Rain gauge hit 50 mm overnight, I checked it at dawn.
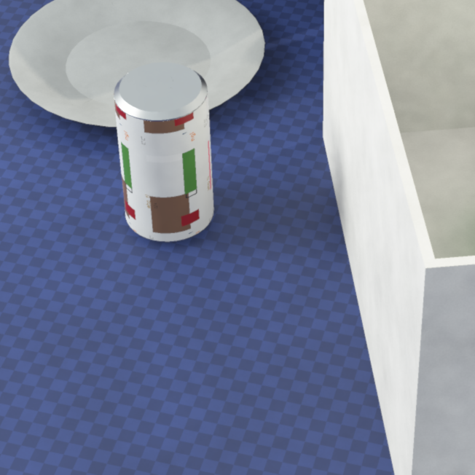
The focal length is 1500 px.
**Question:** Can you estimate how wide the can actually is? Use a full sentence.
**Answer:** The can has a width of 65 mm.

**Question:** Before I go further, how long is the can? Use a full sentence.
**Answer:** Along its longest axis, the can measures 133 mm.

